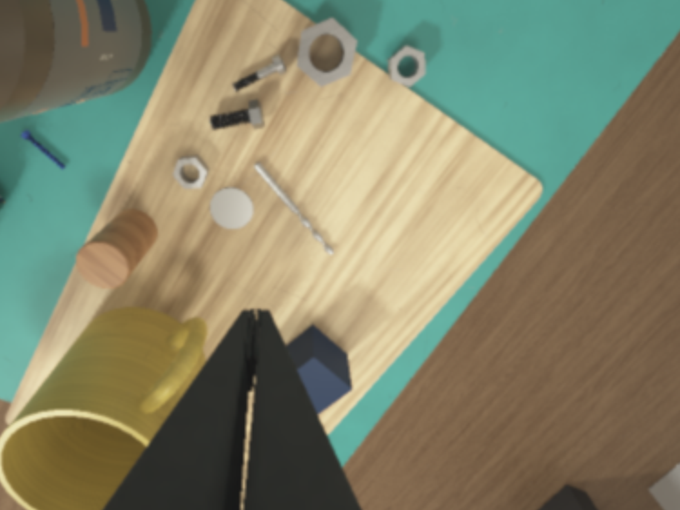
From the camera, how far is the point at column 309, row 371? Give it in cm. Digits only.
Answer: 26
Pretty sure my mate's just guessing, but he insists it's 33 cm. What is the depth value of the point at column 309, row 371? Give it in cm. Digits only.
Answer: 26
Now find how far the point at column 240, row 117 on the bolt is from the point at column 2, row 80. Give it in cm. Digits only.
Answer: 11
